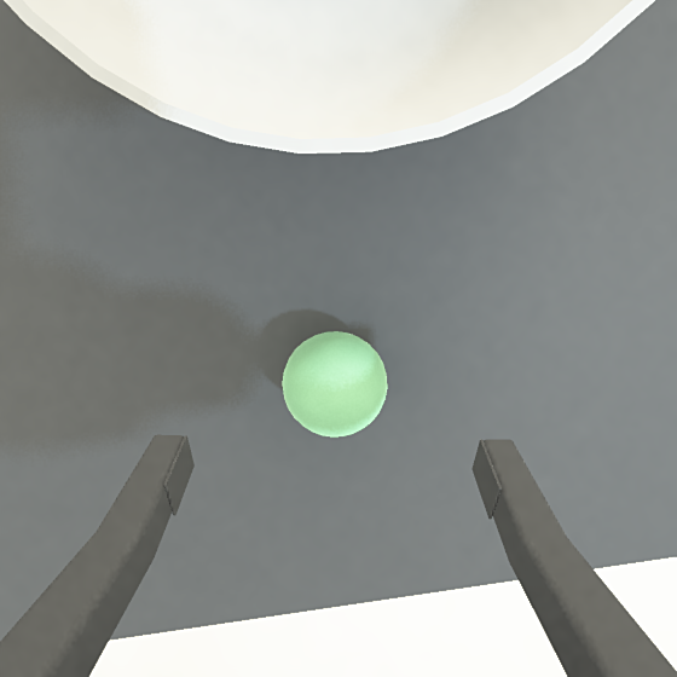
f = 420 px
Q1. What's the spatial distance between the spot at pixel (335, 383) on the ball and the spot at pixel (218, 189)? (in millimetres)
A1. Around 86mm.

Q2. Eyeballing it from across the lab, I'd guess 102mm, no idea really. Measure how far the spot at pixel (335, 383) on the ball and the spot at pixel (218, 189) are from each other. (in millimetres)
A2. Around 86mm.

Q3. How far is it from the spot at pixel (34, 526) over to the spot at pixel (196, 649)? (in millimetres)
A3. Around 1737mm.

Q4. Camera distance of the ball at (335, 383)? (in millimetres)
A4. Around 140mm.

